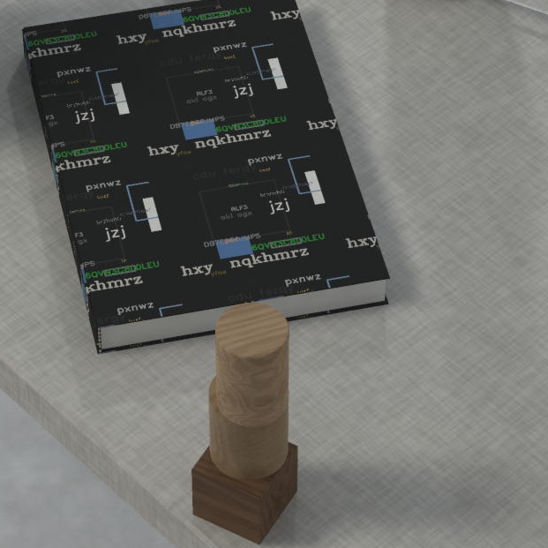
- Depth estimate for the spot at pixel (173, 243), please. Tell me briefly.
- Close to 4.9 feet.
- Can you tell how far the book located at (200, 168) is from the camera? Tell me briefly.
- Its depth is about 5 feet.
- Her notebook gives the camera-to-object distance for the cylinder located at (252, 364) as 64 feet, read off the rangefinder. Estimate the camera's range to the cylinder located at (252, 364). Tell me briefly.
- Roughly 4.3 feet. The 64 feet figure must have the wrong number or unit.
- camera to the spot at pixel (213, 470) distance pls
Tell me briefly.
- Depth: 4.5 feet.
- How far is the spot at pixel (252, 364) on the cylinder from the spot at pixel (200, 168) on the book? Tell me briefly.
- Around 0.8 feet, point to point.
